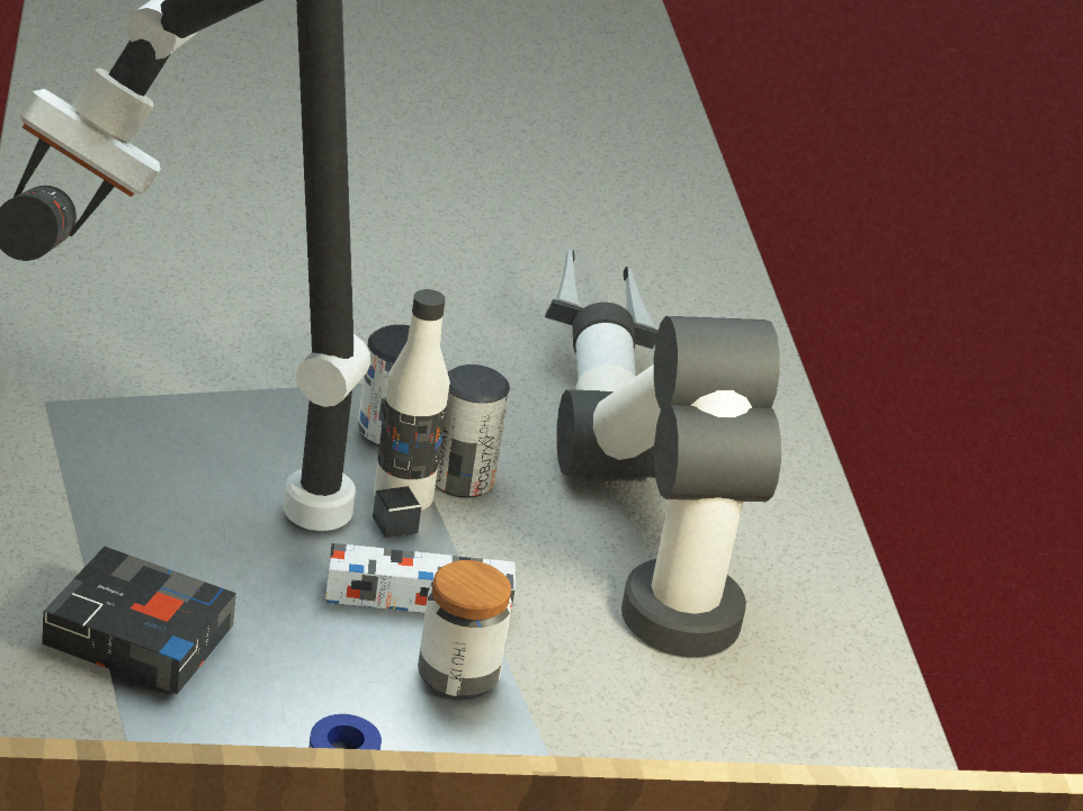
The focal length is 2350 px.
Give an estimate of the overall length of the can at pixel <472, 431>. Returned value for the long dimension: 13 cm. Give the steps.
True size = 13.0 cm (as stated)
There's nothing to calculate: the length is 13.0 cm.
